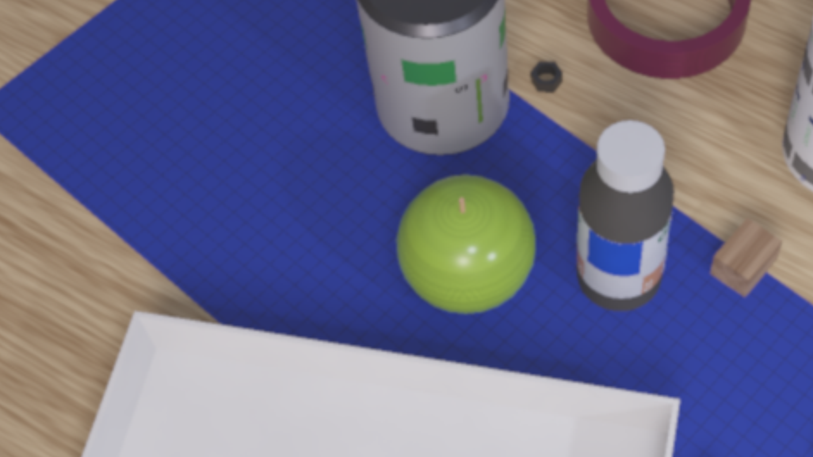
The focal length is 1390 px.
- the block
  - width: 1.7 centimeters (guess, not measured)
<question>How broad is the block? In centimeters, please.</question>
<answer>2.4</answer>
